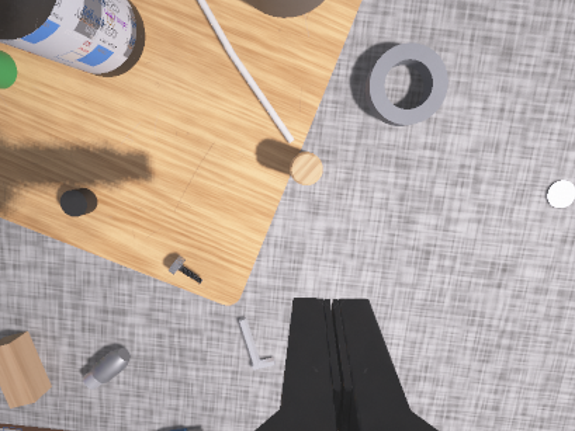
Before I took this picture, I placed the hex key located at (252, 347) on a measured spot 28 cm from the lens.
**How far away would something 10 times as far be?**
Going by the figure you gave, it's 280 cm.

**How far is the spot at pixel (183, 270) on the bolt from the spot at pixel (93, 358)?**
I get 10.7 cm.

